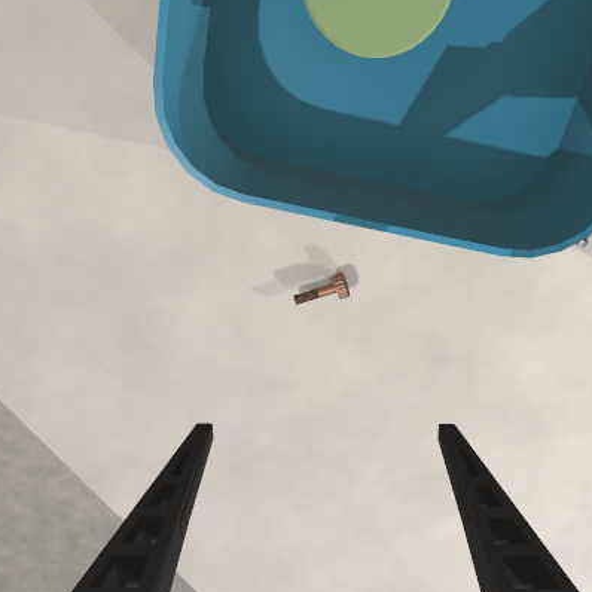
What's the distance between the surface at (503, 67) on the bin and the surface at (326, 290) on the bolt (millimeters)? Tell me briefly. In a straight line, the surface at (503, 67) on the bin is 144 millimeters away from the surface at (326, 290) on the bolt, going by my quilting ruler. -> I get 144 millimeters.
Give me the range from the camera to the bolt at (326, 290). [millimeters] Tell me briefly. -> 294 millimeters from the camera.
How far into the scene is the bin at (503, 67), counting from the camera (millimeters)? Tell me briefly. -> 241 millimeters from the camera.
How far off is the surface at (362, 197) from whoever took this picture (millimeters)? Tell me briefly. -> It's 240 millimeters away.
